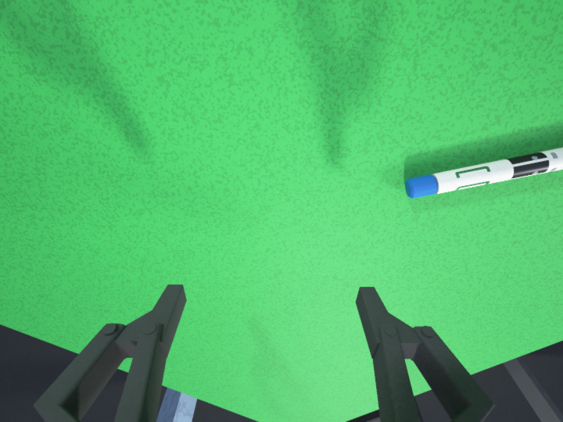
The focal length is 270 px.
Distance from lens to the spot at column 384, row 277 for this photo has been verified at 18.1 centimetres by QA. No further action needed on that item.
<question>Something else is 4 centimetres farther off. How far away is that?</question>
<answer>That would be 22.1 centimetres.</answer>
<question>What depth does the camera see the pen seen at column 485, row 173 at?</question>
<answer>It's 12.9 centimetres away.</answer>
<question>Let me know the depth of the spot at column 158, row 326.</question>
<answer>10.6 centimetres.</answer>
